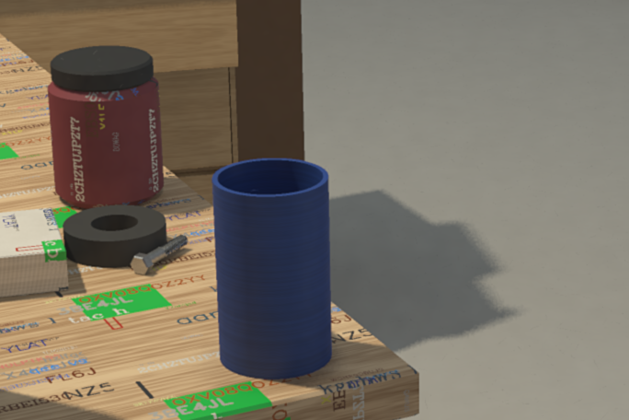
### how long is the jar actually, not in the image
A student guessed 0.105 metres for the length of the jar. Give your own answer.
0.116 metres

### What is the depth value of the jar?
1.321 metres

